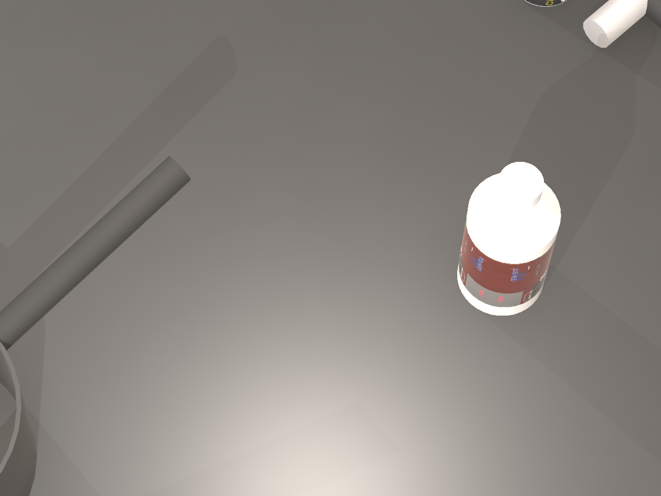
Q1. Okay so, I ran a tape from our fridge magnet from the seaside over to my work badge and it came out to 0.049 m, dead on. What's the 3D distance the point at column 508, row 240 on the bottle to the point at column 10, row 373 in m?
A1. roughly 0.34 m

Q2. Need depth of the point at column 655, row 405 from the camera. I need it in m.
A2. The camera is 1.3 m from the point at column 655, row 405.

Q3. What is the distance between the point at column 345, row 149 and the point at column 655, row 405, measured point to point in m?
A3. ~0.3 m

